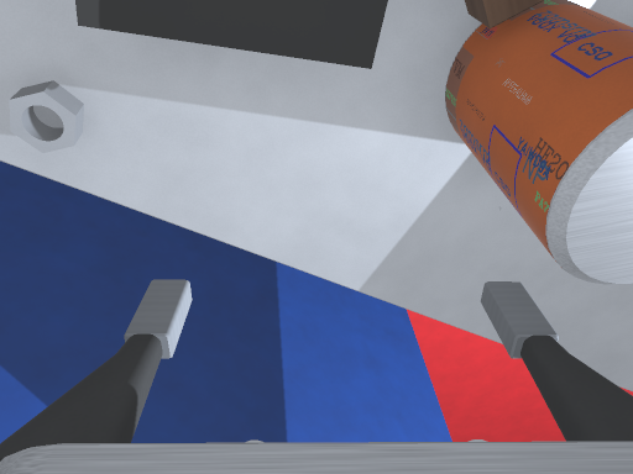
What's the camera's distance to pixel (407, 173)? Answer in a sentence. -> The z-distance from the camera to pixel (407, 173) is 0.26 m.
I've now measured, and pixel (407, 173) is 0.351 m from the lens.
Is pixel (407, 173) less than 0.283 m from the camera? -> No
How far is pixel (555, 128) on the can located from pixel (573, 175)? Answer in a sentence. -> Pixel (555, 128) on the can and pixel (573, 175) are 0.025 m apart.
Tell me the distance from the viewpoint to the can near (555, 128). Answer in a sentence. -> The camera sees the can near (555, 128) at a depth of 0.202 m.
